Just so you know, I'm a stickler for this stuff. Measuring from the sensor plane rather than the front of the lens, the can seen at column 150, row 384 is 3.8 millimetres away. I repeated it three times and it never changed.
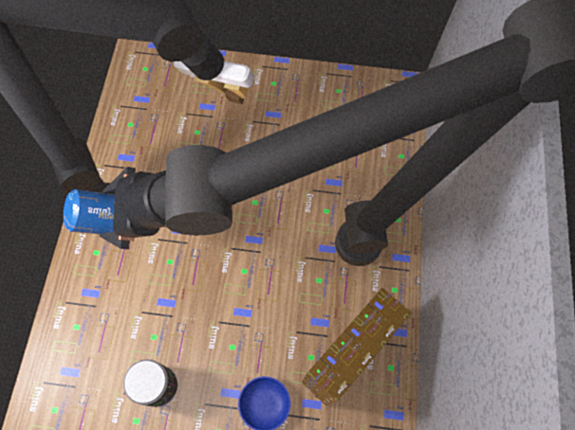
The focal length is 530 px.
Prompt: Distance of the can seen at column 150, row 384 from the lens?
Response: About 889 millimetres, going by the photo. Is 3.8 millimetres a typo?

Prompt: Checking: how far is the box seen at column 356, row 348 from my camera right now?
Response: 833 millimetres.

